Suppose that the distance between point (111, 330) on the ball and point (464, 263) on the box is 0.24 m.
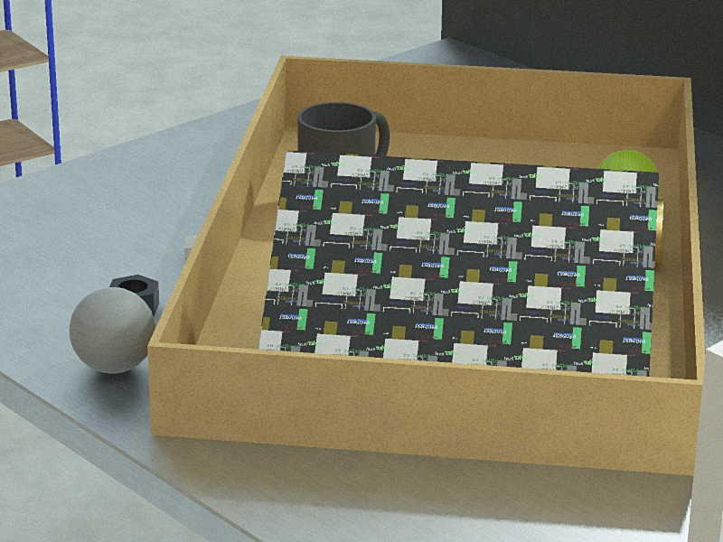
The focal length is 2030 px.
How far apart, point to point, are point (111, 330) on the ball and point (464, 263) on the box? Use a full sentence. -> The vector from point (111, 330) on the ball to point (464, 263) on the box has a length of 0.24 m.
